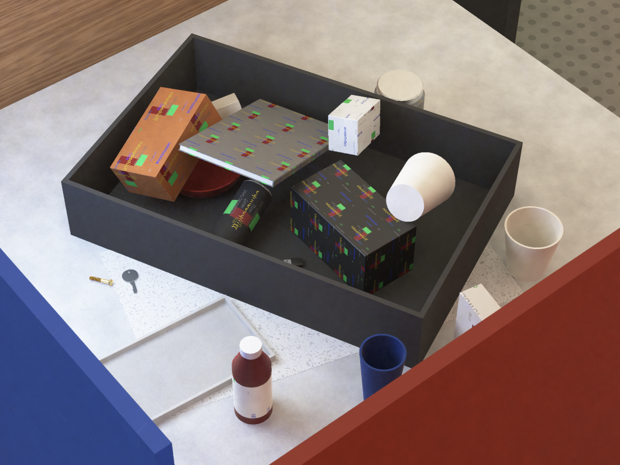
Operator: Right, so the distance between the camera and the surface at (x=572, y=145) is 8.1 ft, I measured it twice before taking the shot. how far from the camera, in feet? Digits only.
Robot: 8.1
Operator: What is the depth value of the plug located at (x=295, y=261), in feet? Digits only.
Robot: 7.4
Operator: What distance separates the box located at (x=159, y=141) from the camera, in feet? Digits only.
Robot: 7.4
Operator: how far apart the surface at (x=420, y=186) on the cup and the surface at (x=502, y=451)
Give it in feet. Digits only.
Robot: 1.7
